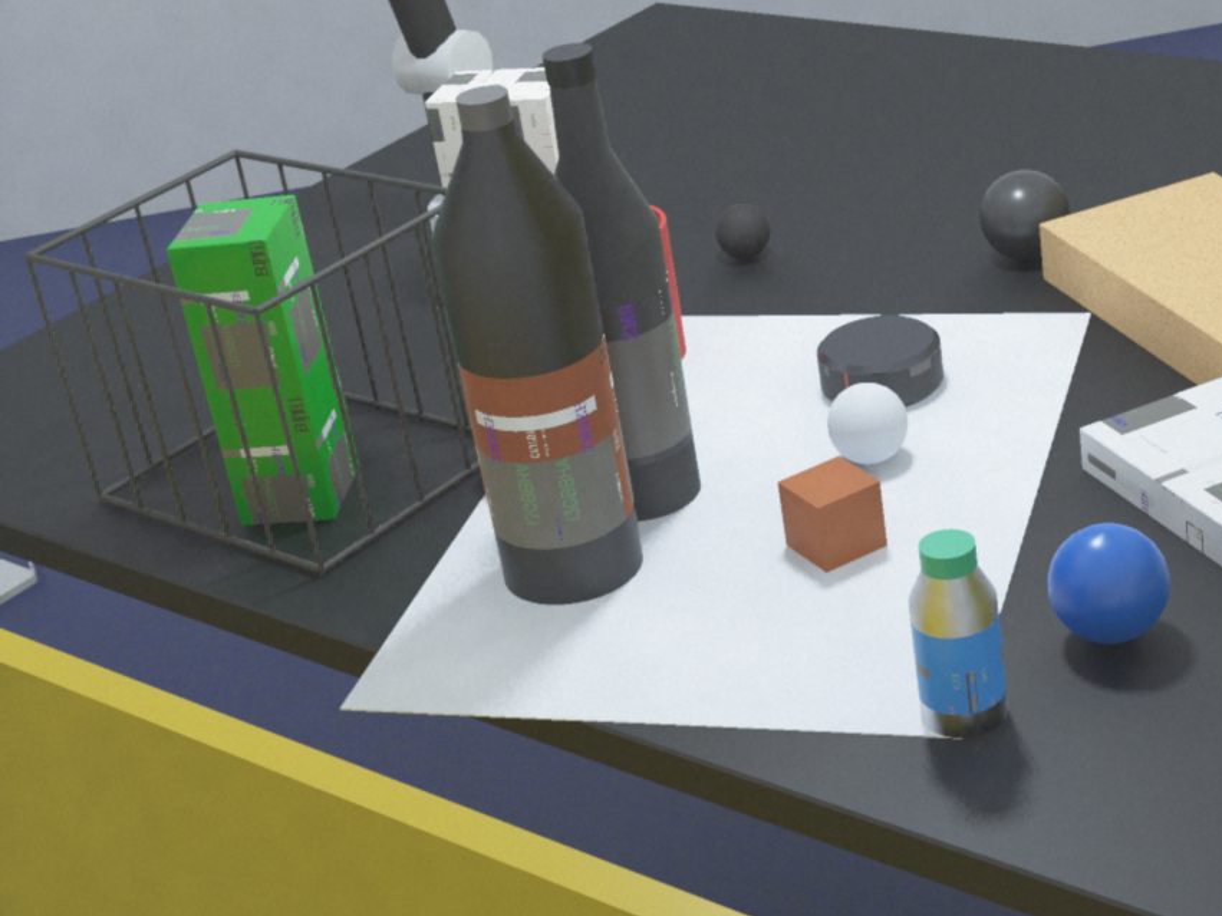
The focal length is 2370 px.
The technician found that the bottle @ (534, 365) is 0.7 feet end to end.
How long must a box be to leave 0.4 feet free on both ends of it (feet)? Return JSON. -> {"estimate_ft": 1.5}
